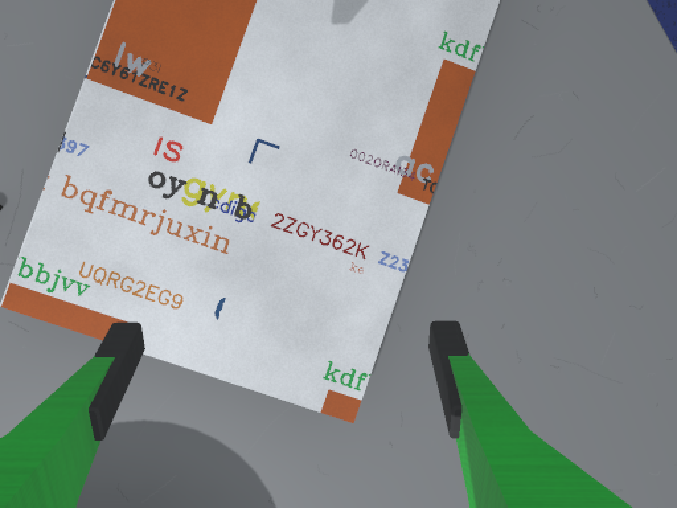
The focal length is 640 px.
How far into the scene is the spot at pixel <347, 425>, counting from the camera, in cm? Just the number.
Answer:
27.4
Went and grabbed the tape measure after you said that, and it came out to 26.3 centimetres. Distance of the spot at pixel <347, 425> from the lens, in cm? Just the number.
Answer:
26.3
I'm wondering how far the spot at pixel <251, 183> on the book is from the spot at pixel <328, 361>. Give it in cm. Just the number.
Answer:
7.3
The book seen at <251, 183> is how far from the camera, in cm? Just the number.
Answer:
24
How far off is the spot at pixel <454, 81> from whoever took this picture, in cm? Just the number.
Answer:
24.8
